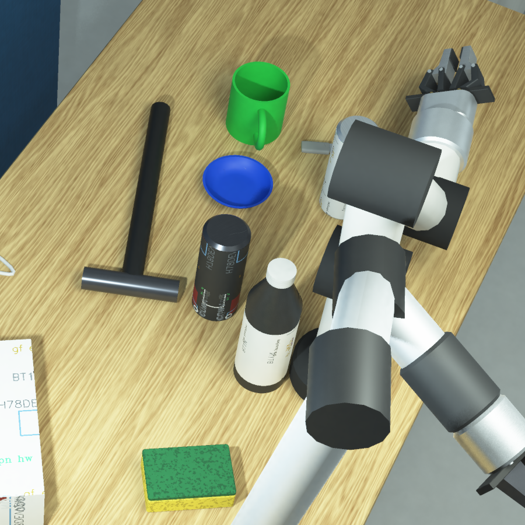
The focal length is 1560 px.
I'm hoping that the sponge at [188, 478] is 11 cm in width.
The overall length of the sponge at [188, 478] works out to 9 cm.
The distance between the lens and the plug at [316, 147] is 195 cm.
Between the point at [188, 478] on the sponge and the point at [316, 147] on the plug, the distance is 52 cm.
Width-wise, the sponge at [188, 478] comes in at 6 cm.
